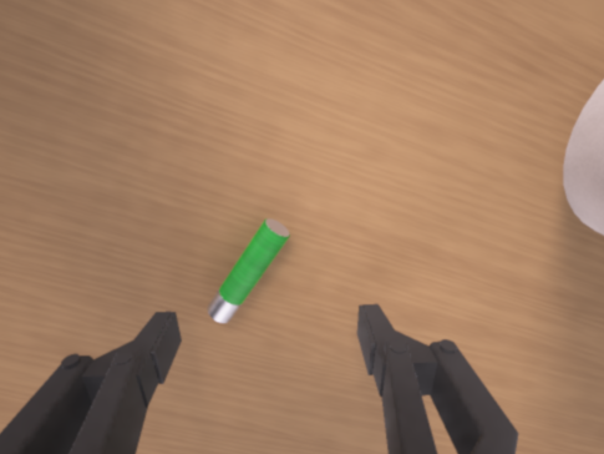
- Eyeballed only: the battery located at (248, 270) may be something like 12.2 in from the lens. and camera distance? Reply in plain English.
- About 4.4 in.
